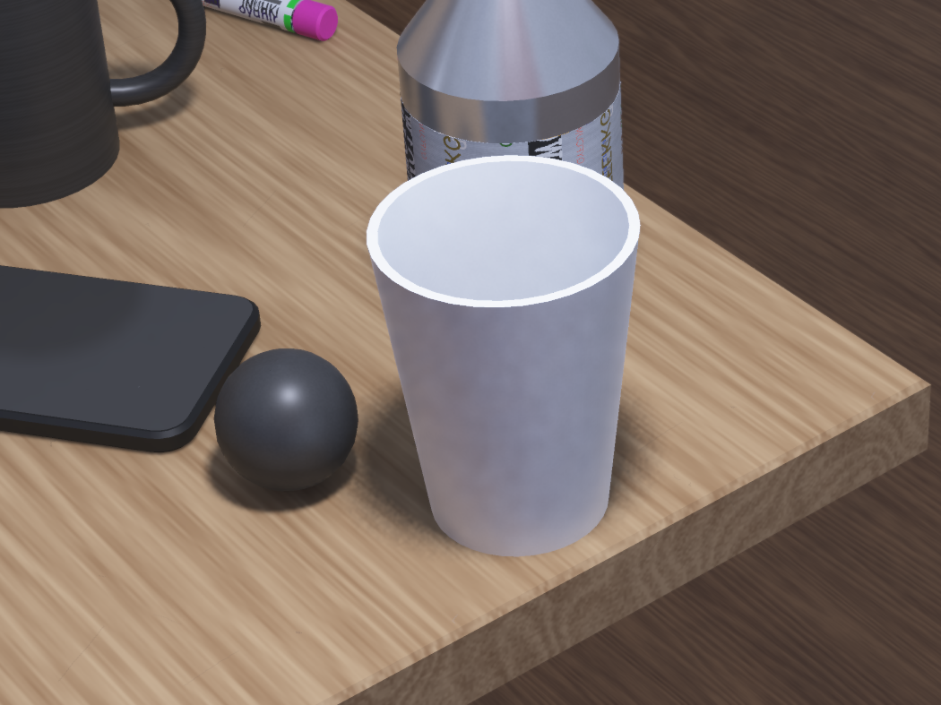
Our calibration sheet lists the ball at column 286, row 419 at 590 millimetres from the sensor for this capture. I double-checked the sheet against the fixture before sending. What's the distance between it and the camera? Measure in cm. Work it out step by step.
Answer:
Depth: about 59.0 cm (given)
Answer: 59.0 cm
